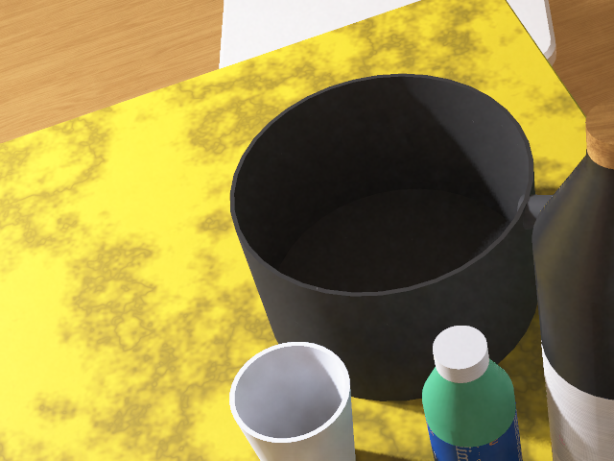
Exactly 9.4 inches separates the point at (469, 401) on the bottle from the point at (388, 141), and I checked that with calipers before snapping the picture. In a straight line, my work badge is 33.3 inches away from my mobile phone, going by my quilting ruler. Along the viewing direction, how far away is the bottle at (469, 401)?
Approximately 24.7 inches
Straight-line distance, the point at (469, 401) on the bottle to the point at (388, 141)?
9.4 inches
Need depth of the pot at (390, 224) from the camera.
Approximately 33 inches
